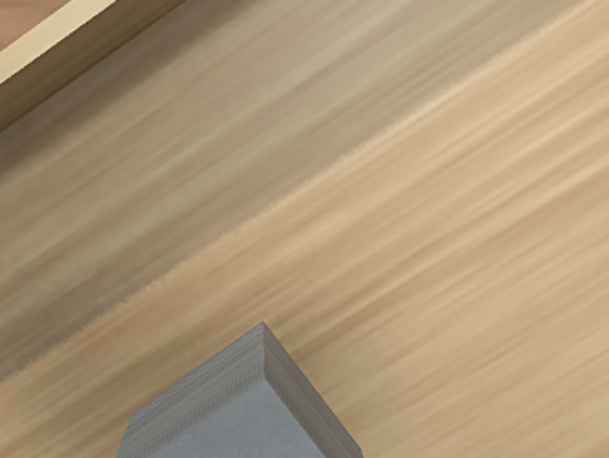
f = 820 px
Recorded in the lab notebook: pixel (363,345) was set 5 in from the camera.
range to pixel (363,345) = 5 in
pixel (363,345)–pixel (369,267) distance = 0.5 in
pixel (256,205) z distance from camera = 4.8 in
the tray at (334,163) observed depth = 4.8 in
